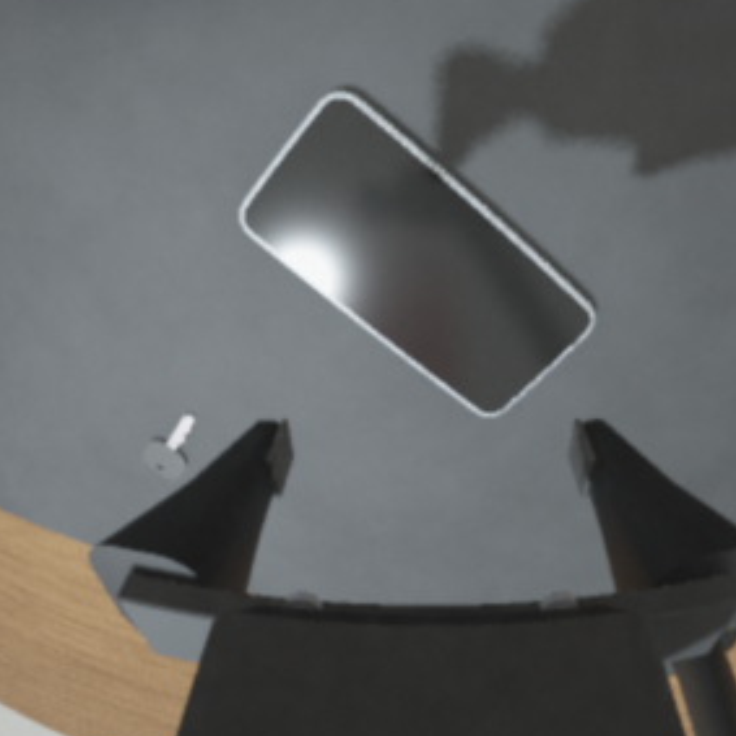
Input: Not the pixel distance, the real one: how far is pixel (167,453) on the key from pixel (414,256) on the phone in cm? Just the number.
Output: 18.5
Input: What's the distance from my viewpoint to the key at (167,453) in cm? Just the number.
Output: 29.3
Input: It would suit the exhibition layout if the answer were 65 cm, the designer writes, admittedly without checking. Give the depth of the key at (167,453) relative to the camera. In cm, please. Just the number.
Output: 29.3
